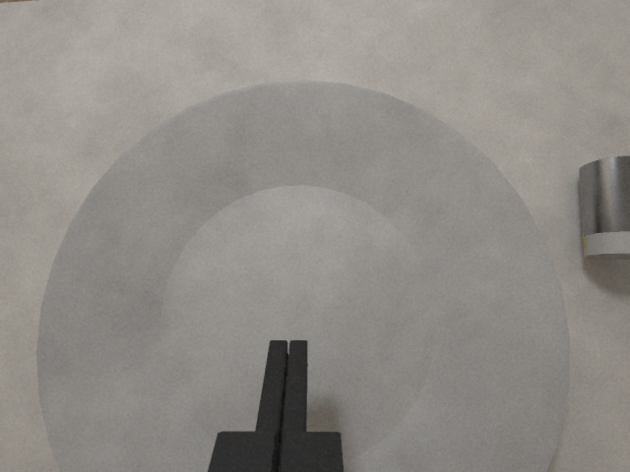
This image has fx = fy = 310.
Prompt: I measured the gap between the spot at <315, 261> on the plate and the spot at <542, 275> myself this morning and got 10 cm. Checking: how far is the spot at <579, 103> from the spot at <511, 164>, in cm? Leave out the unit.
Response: 5

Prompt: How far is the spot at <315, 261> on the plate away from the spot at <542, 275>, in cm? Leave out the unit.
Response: 10

